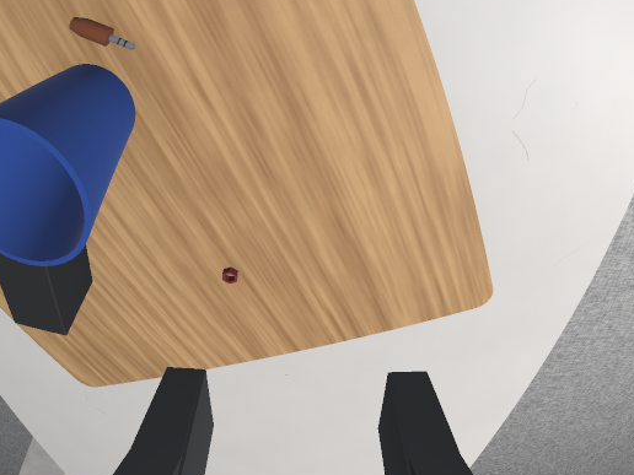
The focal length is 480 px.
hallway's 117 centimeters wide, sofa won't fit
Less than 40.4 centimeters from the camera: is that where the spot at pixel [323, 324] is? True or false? True.
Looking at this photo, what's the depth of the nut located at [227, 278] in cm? Close to 31 centimeters.
